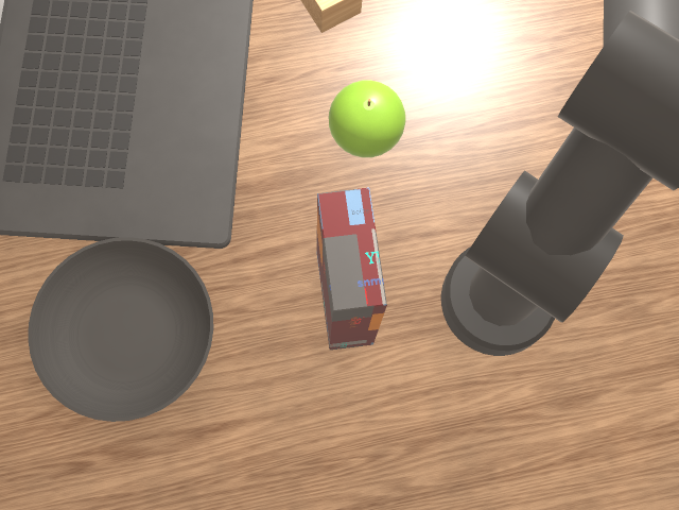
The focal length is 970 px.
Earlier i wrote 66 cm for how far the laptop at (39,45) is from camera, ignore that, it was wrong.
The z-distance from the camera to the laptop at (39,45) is 91.1 cm.
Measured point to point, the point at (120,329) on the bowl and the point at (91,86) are 23.3 cm apart.
